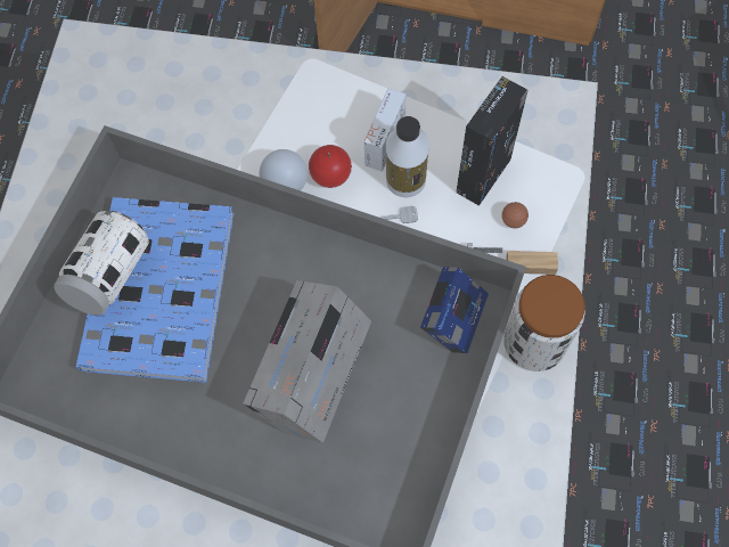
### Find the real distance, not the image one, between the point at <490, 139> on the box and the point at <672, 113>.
About 55.4 inches.

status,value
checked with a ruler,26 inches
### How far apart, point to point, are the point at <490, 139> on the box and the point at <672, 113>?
26 inches.

